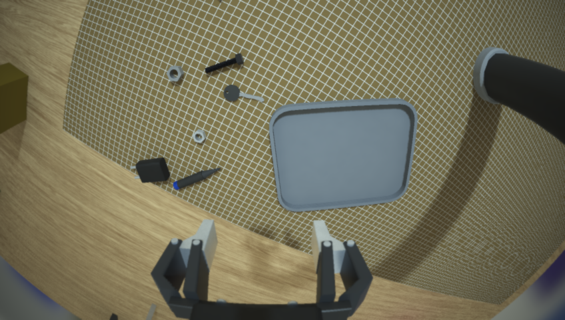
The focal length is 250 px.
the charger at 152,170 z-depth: 13.5 inches
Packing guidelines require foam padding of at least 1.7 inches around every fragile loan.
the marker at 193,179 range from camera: 14 inches
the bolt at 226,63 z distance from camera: 11.2 inches
